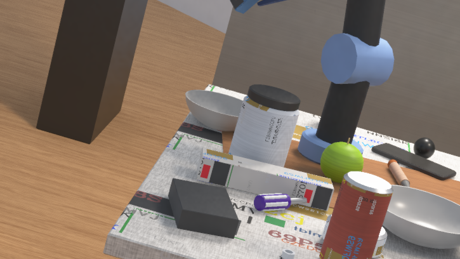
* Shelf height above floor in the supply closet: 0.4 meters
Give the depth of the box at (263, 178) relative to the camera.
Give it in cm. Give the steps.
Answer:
Physical size ≈ 20.1 cm
Opposite edges: (198, 163), (331, 195)
Size in pixels = √((331 − 198)² + (195 − 163)²) = 137 px
Focal length ≈ 1180 px
Distance = focal length × physical size / size in pixels = 1180 × 20.1 / 137 = 173.1 cm
